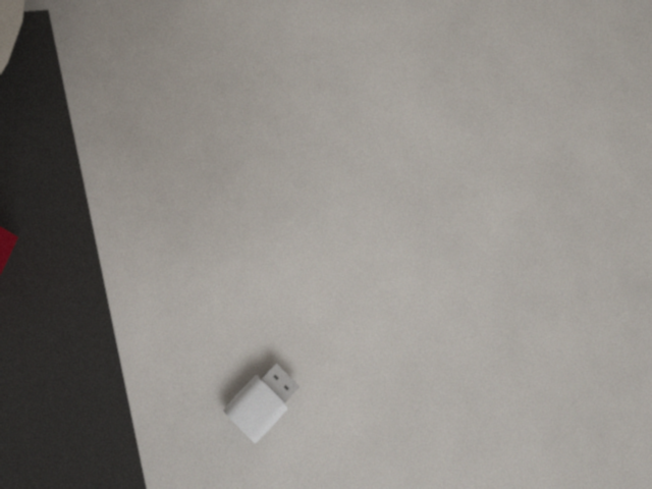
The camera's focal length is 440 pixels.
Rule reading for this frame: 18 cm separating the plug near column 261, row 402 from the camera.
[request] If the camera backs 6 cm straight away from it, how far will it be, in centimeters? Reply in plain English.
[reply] That would be 24 cm.
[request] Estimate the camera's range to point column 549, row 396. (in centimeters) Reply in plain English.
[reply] It's 22.1 cm away.
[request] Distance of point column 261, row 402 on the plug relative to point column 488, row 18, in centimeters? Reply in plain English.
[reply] It comes to 25.3 cm.
